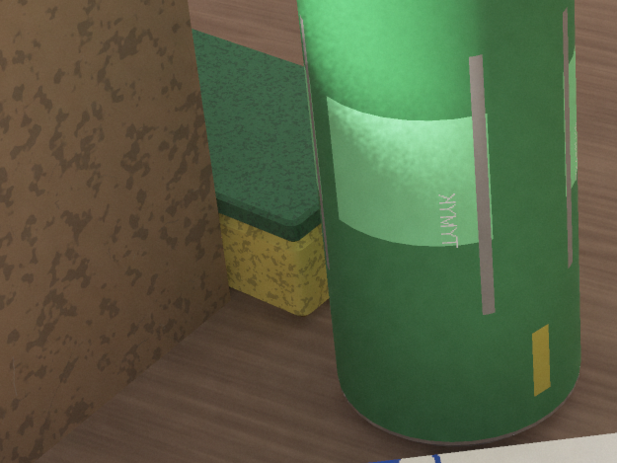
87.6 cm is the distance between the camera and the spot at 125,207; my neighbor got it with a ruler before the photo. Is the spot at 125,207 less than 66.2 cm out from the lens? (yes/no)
No
